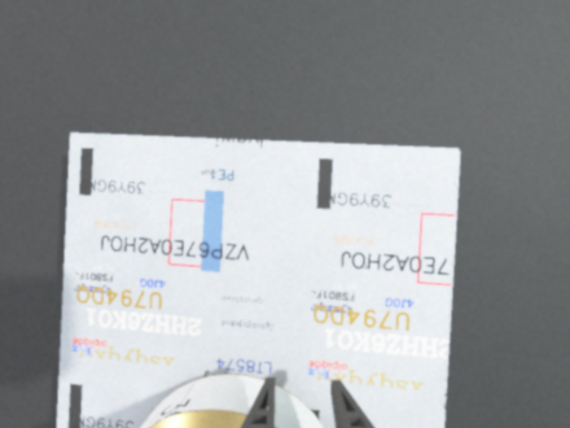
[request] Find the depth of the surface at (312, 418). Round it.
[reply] 16 centimetres or so.
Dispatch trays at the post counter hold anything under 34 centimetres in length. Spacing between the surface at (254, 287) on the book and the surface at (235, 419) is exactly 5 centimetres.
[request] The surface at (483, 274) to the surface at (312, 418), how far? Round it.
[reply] Straight line: 10 centimetres.
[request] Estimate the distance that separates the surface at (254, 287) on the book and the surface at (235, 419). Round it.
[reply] Straight line: 5 centimetres.
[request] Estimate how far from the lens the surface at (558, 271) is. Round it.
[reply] Depth: 19 centimetres.
